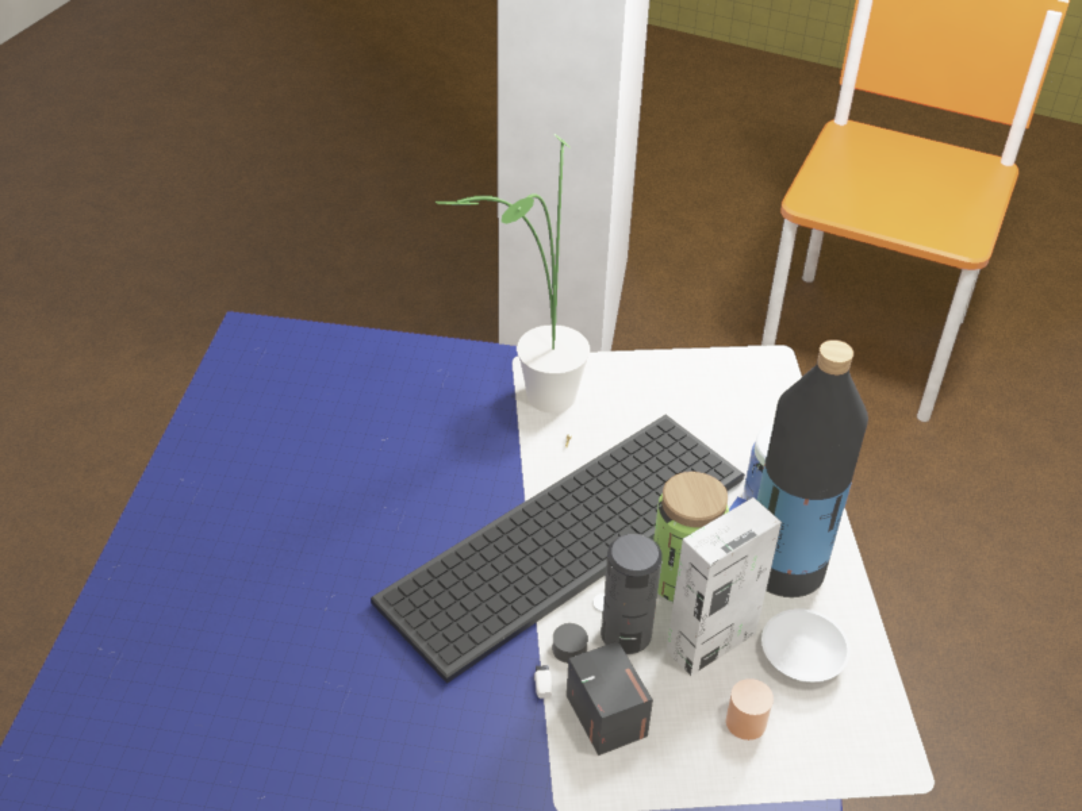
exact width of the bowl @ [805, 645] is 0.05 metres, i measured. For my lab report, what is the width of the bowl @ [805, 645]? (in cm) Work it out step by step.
Real size = 5.0 cm (as stated)
So the width is 5.0 cm.
